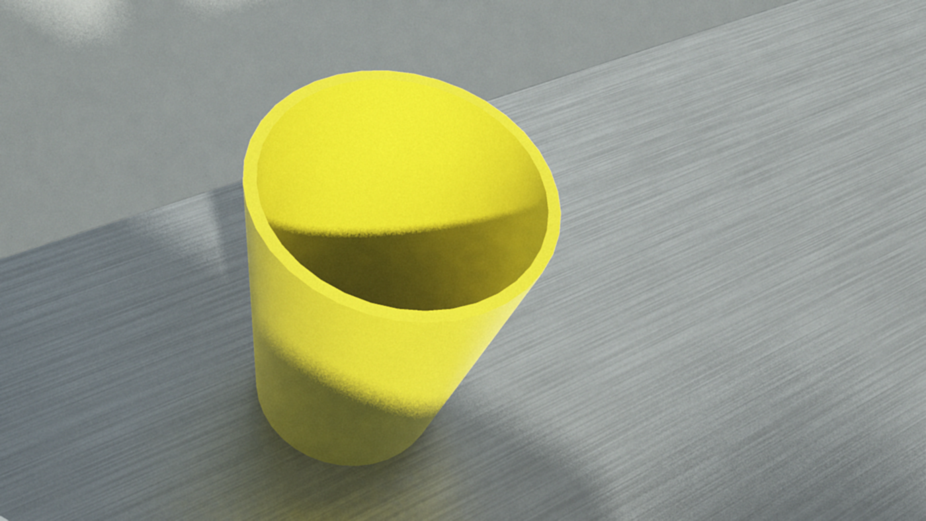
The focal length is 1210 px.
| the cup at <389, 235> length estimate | 100mm |
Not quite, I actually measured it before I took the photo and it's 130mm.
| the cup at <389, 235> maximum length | 130mm |
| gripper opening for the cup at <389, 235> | 92mm |
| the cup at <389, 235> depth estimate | 440mm |
